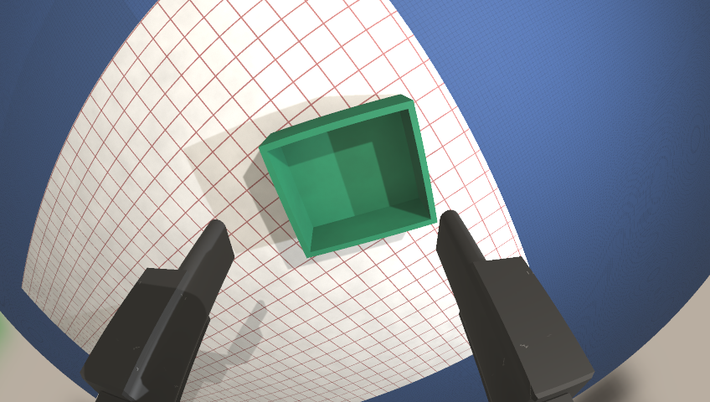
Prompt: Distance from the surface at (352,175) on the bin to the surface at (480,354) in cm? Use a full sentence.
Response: The distance from the surface at (352,175) on the bin to the surface at (480,354) is 32 centimeters.

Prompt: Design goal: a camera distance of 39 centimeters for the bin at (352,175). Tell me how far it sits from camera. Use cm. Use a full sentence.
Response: Seen from the camera, the bin at (352,175) lies at a depth of 38 centimeters.

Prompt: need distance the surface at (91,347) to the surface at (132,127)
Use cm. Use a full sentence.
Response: A string stretched from the surface at (91,347) to the surface at (132,127) would measure 79 centimeters.

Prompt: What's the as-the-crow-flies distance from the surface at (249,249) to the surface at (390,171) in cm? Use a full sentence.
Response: In the real scene, the surface at (249,249) and the surface at (390,171) are separated by 24 centimeters, point to point.

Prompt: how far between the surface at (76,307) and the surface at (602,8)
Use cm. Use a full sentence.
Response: The segment joining the surface at (76,307) and the surface at (602,8) has a length of 211 centimeters.

